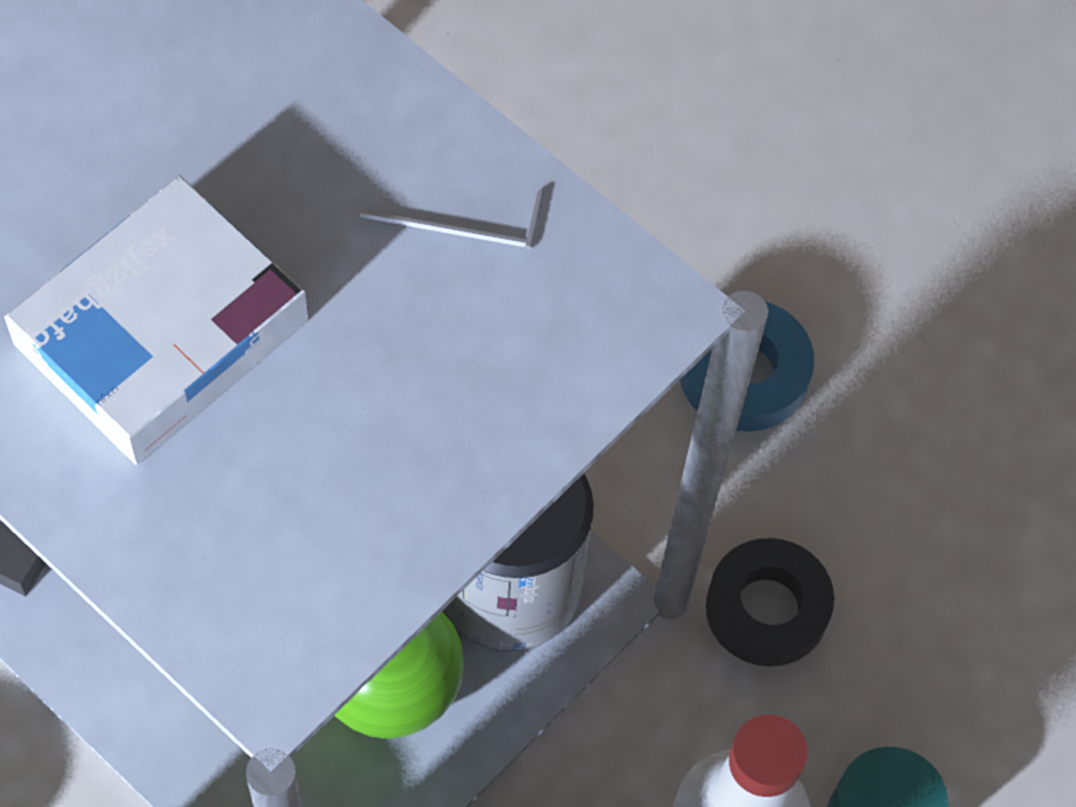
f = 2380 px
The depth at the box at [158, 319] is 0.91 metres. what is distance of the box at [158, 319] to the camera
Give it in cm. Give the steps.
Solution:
Depth = 91.0 cm (from the question)
Answer: 91.0 cm
